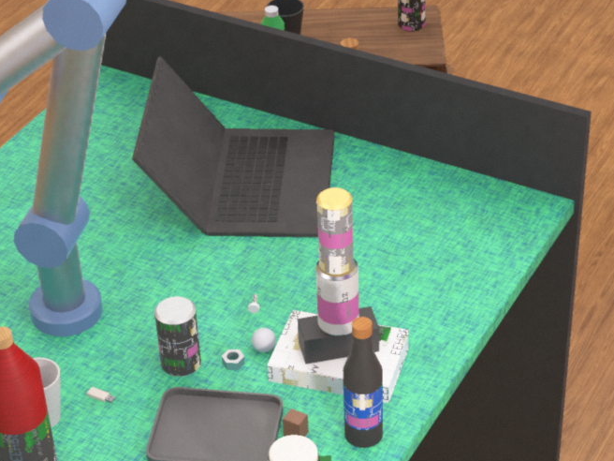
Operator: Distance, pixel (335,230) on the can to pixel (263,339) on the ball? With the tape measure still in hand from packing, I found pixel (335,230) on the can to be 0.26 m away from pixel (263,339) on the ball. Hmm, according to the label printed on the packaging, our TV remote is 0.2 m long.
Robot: 0.26 m.
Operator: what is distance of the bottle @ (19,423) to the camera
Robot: 2.03 m.
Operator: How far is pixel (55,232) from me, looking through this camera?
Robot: 2.26 m.
